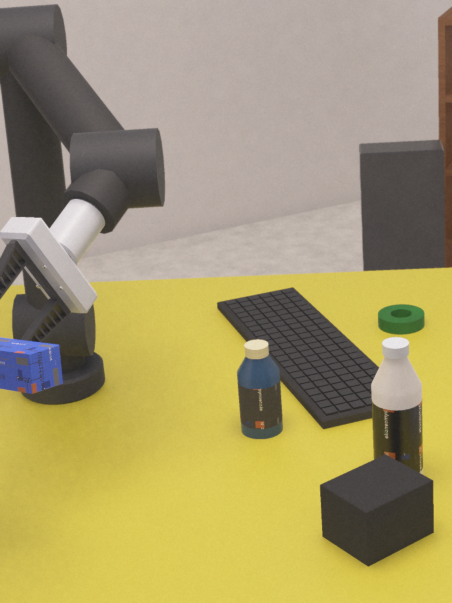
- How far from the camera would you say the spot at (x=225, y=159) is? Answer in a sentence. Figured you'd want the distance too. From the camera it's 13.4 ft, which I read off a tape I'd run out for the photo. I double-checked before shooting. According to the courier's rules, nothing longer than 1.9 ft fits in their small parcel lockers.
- That's given as 13.4 ft.
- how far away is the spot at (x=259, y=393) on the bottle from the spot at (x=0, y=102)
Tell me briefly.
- 8.4 ft
